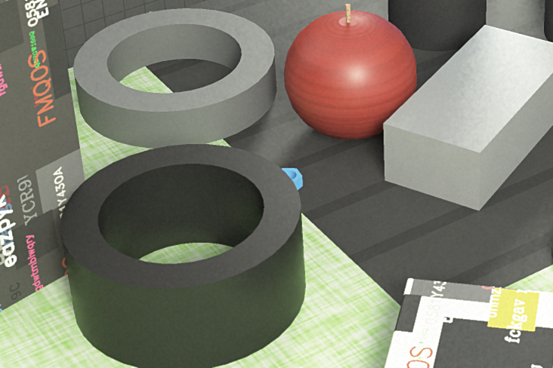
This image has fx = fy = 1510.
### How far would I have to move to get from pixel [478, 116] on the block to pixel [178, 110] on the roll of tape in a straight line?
about 0.162 metres

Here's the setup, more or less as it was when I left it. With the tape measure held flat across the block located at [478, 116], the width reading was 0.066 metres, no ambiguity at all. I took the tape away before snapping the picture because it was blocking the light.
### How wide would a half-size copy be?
0.033 metres

